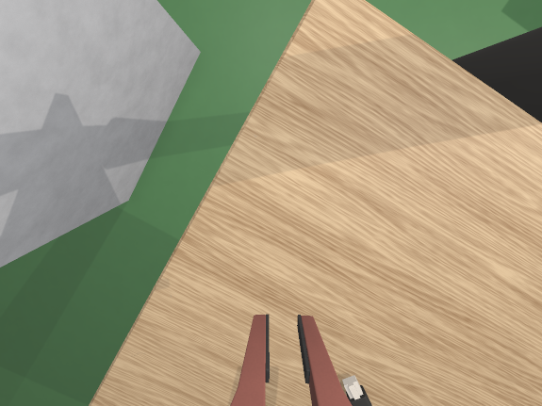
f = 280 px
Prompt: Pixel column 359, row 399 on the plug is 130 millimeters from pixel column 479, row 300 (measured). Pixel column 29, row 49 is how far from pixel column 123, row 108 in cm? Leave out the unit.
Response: 32.9

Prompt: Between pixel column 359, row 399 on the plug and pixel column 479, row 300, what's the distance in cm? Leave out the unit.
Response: 13

